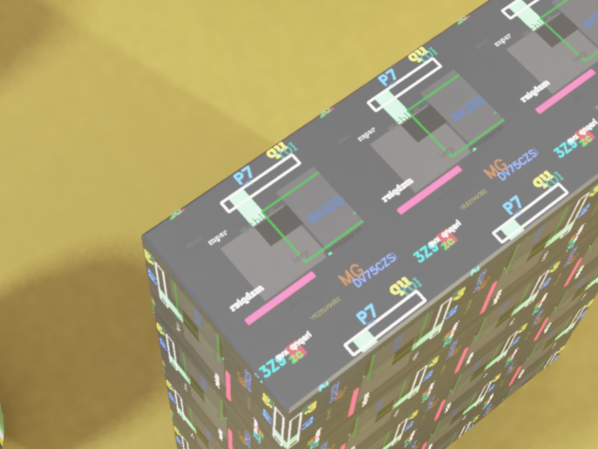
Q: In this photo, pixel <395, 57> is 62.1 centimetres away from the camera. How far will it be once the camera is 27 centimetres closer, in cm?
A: 35.1 centimetres
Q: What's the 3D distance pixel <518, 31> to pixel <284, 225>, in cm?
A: 9 centimetres
